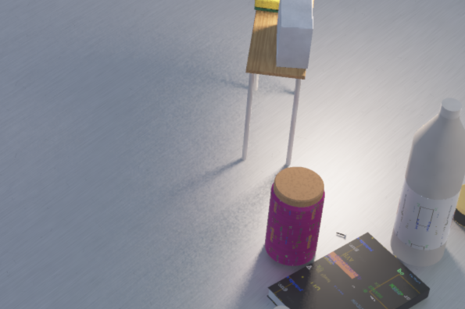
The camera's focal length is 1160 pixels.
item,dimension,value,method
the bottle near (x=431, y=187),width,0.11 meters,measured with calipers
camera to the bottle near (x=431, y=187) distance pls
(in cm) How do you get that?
Physical size ≈ 11.0 cm, as given
Edges: (404, 175), (460, 187)
Apparent size = √((460 − 404)² + (187 − 175)²) = 57 px
Depth = focal length × physical size ÷ apparent size = 1160 × 11.0 ÷ 57 = 223.9 cm
